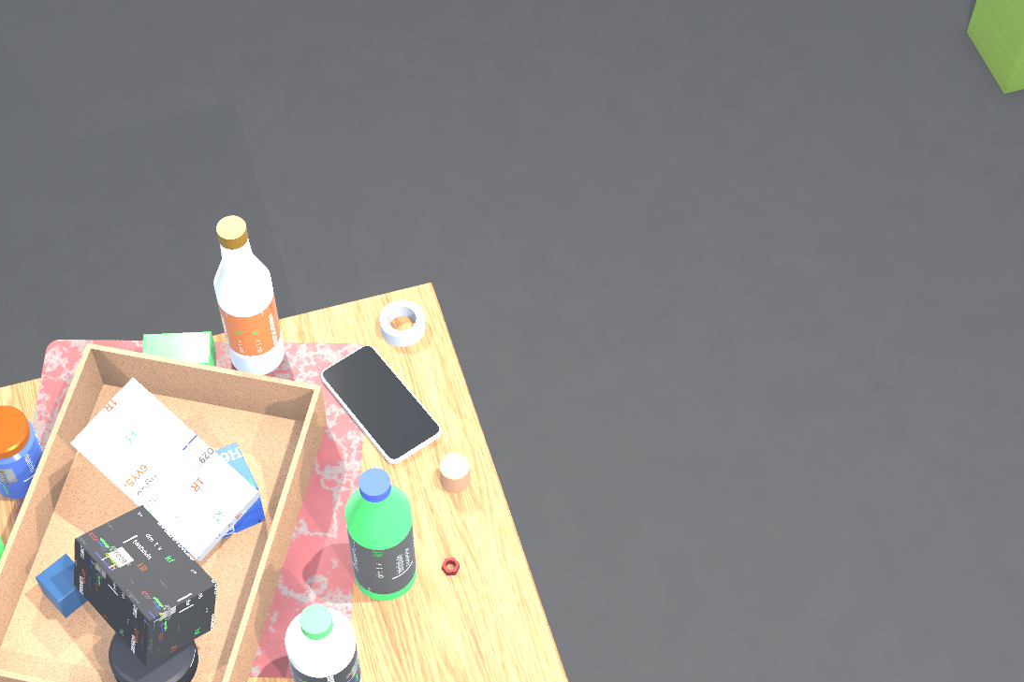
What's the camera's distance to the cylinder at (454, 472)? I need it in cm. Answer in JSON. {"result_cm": 184}
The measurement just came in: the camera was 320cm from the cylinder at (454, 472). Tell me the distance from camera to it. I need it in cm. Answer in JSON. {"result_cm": 320}
